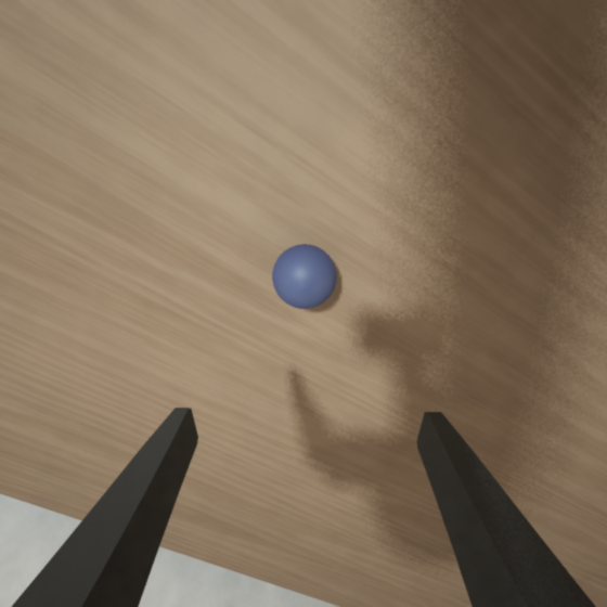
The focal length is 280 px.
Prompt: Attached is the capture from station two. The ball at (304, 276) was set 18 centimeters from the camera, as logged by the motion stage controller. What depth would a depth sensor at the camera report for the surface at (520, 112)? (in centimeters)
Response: 16.9 centimeters.

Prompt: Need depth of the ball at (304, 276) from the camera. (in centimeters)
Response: Depth: 18 centimeters.

